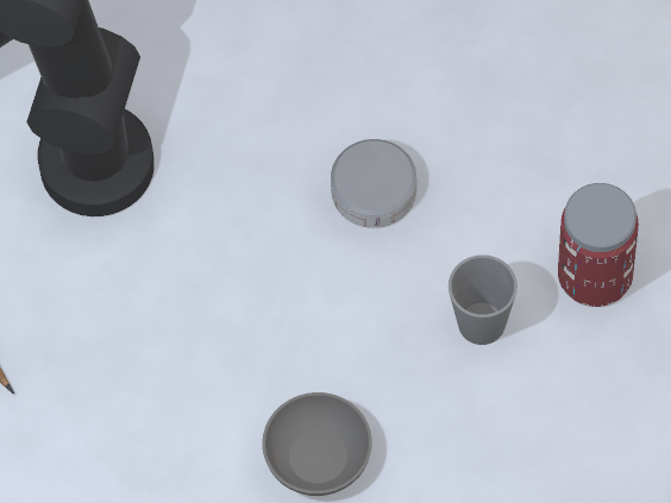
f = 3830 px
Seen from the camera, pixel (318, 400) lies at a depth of 3.68m.
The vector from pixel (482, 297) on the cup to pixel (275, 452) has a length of 0.26m.
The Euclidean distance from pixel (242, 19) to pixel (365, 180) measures 0.24m.
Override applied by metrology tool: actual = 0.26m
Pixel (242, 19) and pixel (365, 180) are 0.26m apart.
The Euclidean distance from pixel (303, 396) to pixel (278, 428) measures 0.04m.
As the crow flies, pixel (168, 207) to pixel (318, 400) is 0.29m.
